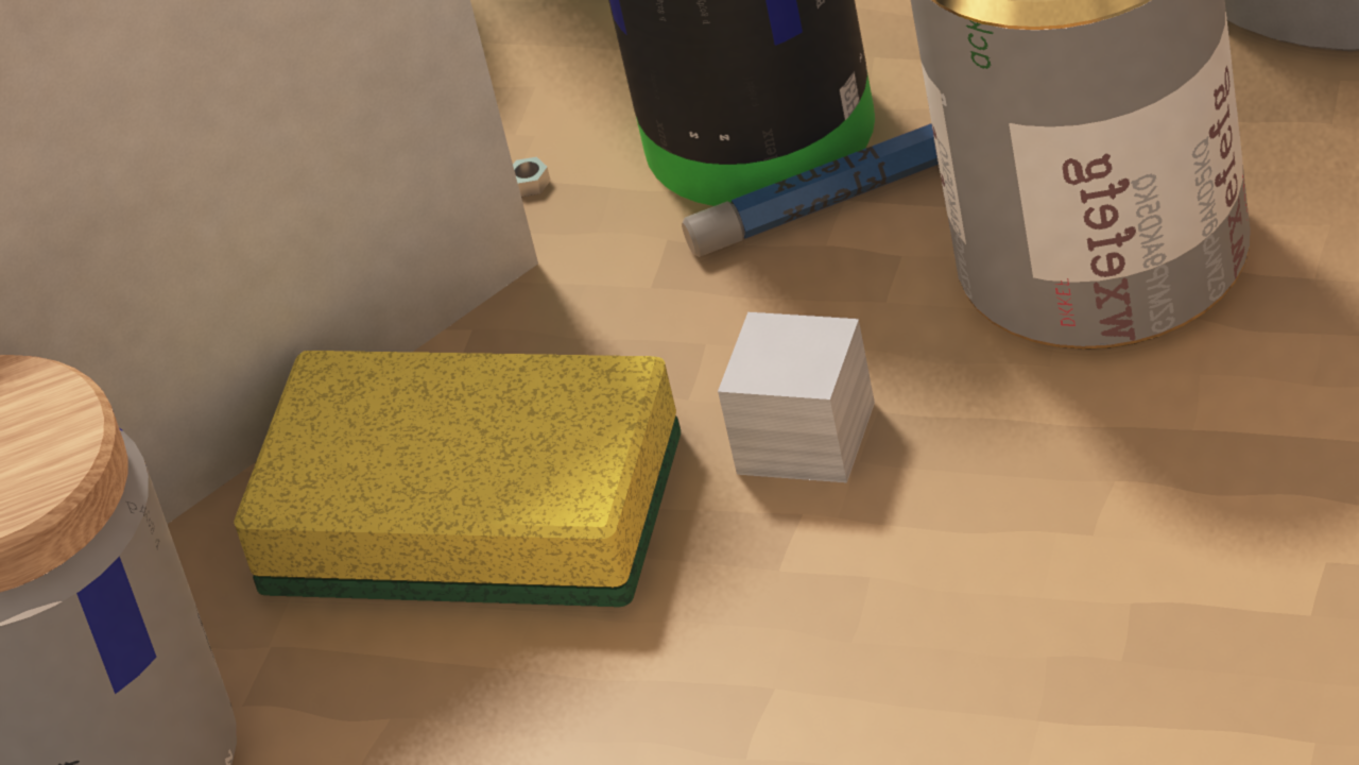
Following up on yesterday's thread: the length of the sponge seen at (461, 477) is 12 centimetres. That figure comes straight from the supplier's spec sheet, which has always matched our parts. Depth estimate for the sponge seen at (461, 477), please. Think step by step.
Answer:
Physical size = 12.0 cm (your figure)
Edges: (252, 473), (666, 482)
Apparent size = sqrt((666 - 252)^2 + (482 - 473)^2) = 414 px
Focal length ≈ 4380 px
Depth = focal length * physical size / apparent size = 4380 * 12.0 / 414 = 127.0 cm
